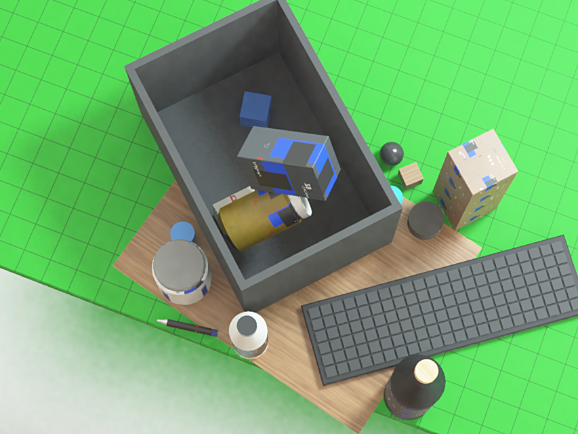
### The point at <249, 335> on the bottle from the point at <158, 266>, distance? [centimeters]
18cm

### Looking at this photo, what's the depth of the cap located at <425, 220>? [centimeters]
207cm

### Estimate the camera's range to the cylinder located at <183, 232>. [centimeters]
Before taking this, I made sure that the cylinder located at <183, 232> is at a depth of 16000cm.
About 207cm, going by the photo. Is 16000cm a typo?

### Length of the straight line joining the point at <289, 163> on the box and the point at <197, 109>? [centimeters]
35cm

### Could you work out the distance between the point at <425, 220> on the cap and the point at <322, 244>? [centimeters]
27cm

